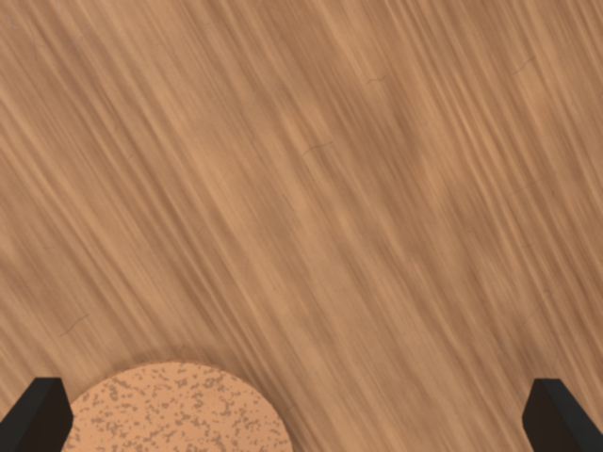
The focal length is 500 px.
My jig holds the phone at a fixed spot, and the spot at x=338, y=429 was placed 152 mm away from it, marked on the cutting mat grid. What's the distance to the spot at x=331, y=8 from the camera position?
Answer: The spot at x=331, y=8 sits 145 mm from the camera.
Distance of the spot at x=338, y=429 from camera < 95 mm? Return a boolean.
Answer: False
